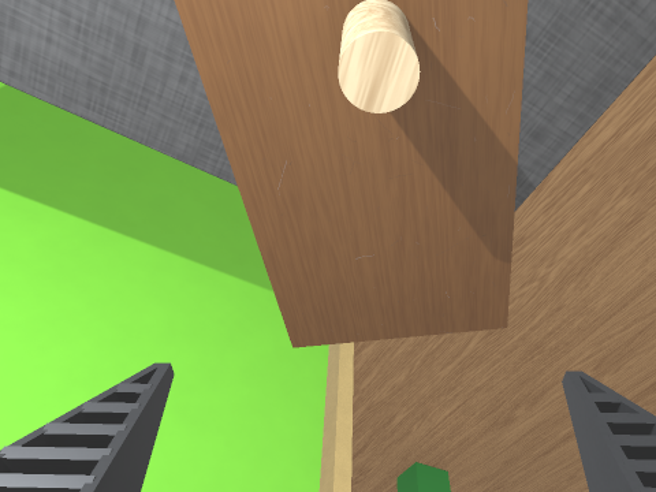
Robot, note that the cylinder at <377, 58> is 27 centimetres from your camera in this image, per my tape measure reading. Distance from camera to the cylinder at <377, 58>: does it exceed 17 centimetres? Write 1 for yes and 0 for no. 1
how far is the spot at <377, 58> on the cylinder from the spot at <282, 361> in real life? 51 centimetres.
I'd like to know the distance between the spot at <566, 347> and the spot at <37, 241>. 158 centimetres.
